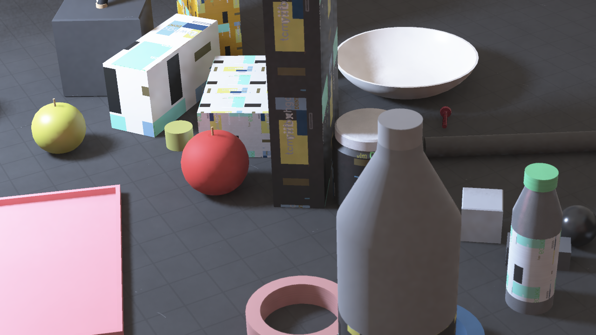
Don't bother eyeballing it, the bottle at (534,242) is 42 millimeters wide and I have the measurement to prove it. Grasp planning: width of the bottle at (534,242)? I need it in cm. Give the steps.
Real span = 4.2 cm (your figure)
No estimate is needed, so the answer is 4.2 cm.
